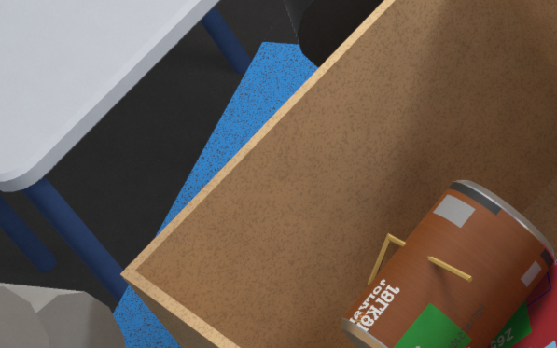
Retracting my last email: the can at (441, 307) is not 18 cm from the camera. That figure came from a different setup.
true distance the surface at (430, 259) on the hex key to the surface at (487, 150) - 19.2 cm
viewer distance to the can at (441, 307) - 108.5 cm
